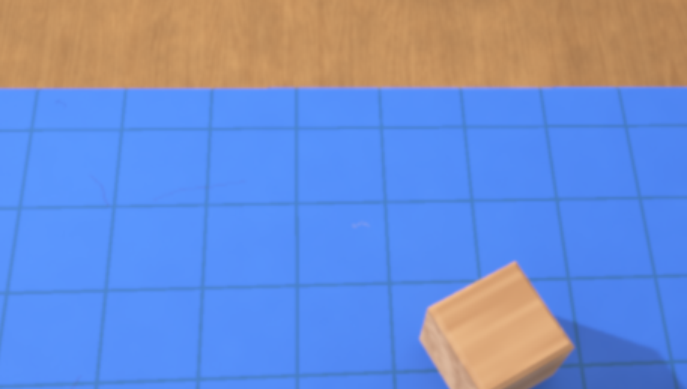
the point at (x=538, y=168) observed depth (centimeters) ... 23
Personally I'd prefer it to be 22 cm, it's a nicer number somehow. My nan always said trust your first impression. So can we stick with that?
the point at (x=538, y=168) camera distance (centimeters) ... 23
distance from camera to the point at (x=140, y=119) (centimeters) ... 23
